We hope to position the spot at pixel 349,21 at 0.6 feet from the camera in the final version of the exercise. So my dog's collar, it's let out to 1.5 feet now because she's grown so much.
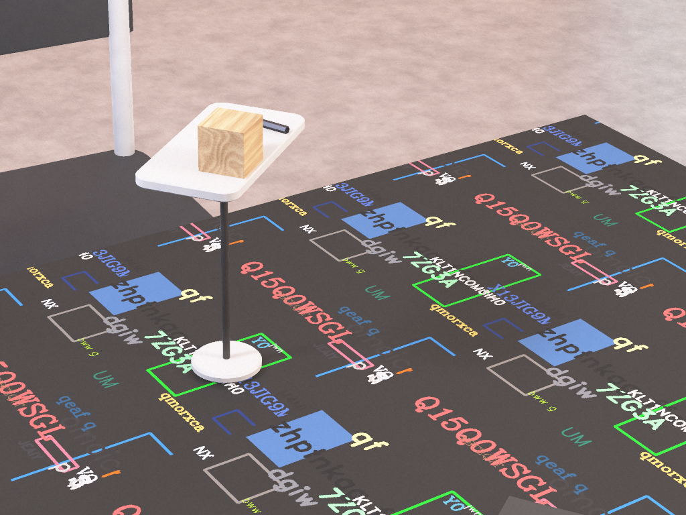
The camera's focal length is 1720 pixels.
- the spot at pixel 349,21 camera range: 13.6 feet
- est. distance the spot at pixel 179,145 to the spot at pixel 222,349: 0.6 feet
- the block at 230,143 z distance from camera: 4.1 feet
